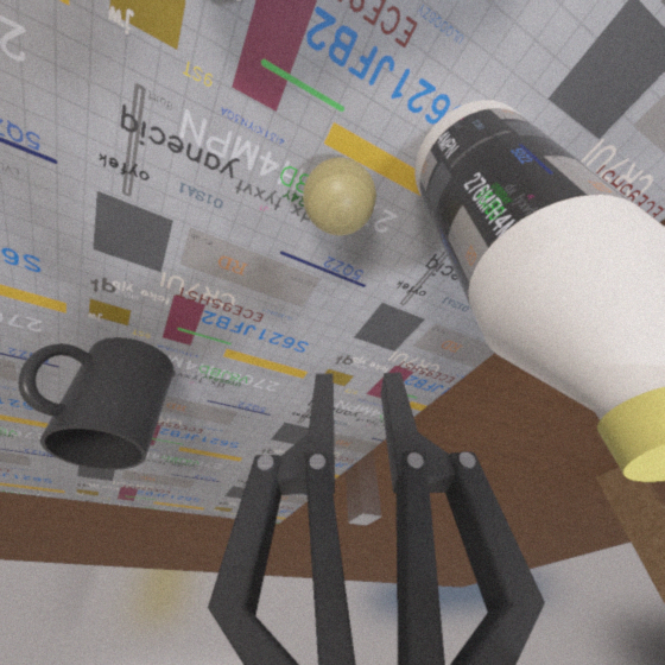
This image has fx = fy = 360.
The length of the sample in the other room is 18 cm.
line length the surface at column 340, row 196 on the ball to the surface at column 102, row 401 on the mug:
23 cm
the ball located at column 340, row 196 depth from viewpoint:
19 cm
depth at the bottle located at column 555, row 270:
11 cm
